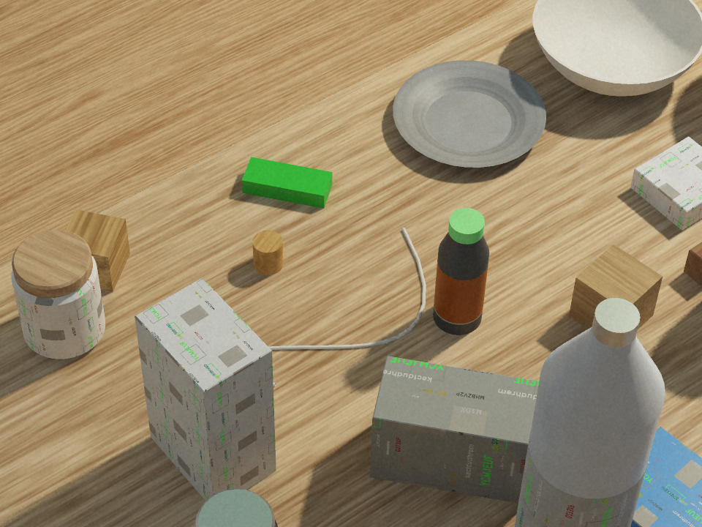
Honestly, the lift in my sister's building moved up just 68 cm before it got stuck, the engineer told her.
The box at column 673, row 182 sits 158 cm from the camera.
